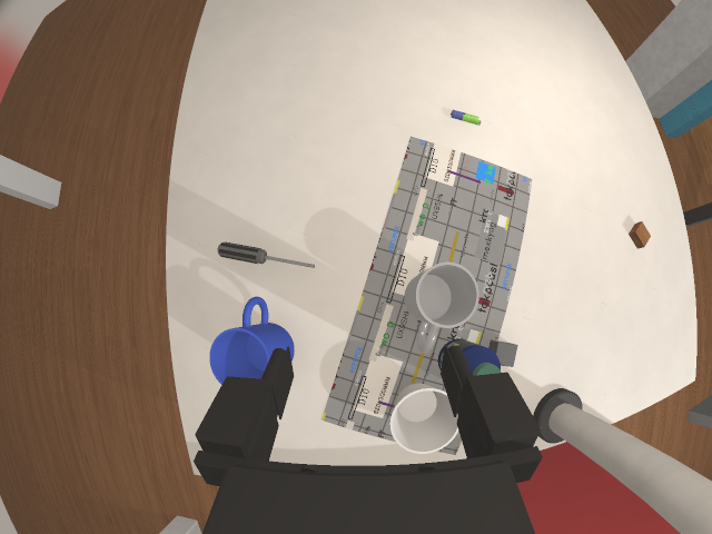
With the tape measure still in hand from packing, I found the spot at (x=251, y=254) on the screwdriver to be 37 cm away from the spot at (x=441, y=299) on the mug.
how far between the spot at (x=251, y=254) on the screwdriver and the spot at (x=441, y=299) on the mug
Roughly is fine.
37 cm.
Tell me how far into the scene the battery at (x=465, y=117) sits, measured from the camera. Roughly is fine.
62 cm.
